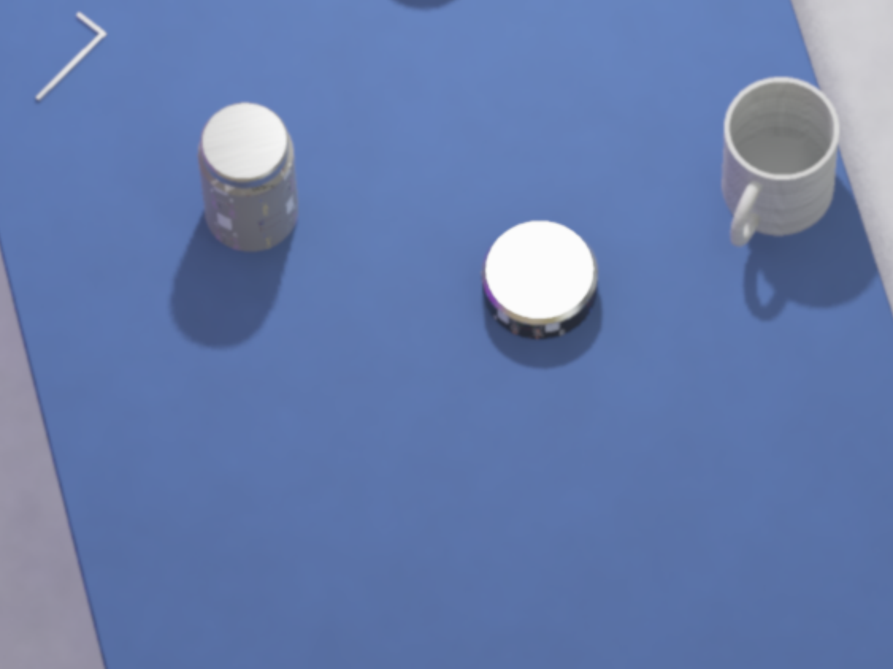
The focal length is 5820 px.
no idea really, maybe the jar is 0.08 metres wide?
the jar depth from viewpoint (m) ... 4.2
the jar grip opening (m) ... 0.07
